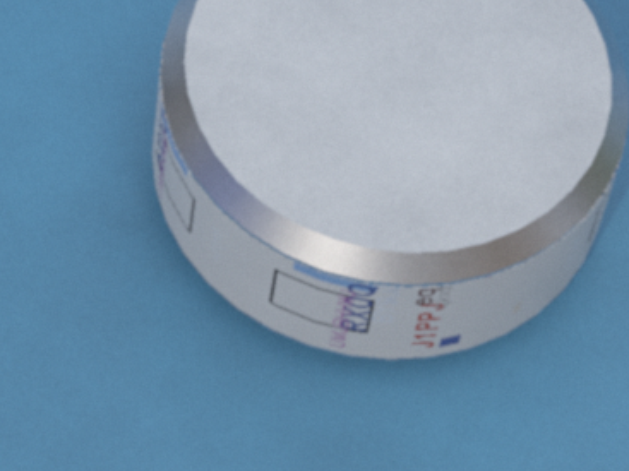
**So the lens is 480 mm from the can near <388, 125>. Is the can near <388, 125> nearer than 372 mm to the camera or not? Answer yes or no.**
No.

